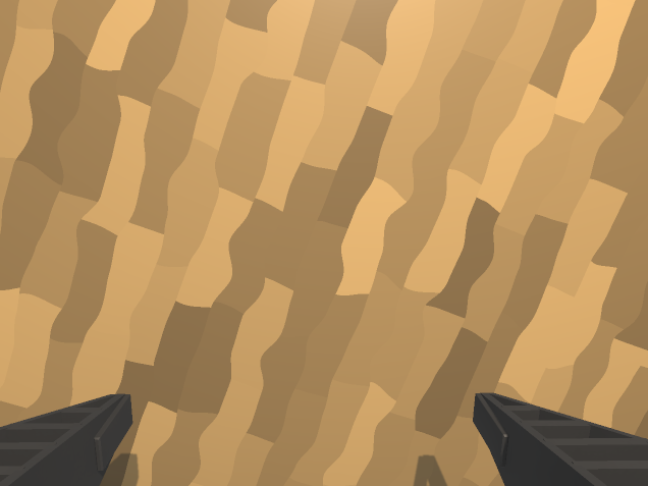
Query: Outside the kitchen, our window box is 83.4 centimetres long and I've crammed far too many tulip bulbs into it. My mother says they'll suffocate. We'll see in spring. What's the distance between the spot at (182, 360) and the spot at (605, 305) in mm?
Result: 145
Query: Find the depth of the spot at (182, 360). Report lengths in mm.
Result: 150
